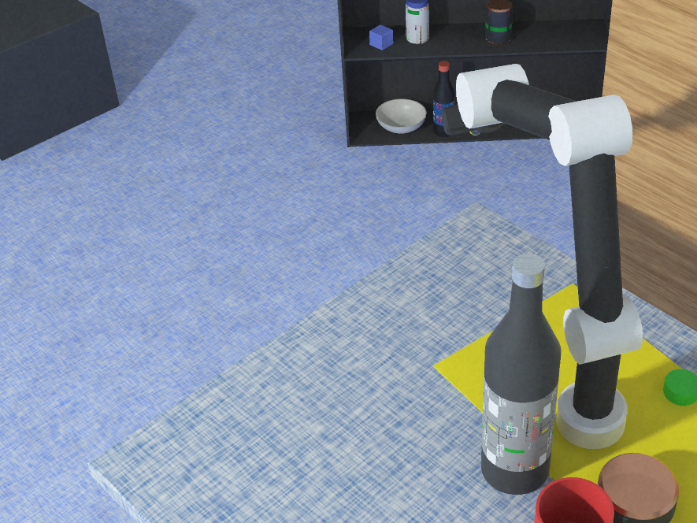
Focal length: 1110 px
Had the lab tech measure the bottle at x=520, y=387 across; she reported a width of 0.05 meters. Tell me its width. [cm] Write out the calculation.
Actual span = 5.0 cm (as stated)
So the width is 5.0 cm.
